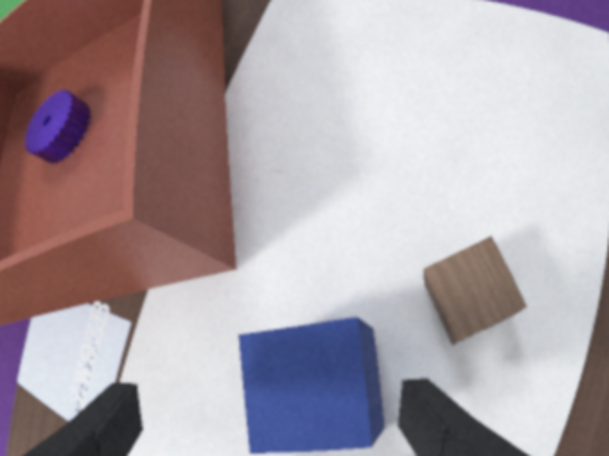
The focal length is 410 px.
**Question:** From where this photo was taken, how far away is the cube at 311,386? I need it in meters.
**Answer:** 0.129

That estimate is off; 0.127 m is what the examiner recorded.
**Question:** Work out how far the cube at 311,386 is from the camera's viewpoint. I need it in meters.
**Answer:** 0.127

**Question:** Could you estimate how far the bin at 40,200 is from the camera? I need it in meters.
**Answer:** 0.264

